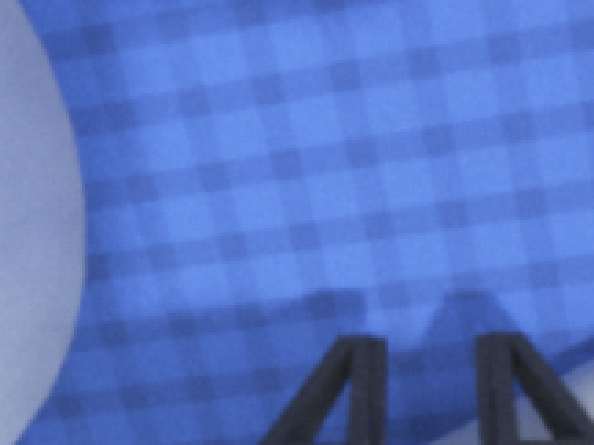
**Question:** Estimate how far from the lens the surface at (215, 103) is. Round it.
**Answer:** 13 centimeters

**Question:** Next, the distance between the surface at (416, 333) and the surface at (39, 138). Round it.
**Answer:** 5 centimeters

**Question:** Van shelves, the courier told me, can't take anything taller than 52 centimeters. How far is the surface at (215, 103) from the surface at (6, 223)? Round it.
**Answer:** 3 centimeters

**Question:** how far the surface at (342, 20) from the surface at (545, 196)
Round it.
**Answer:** 3 centimeters

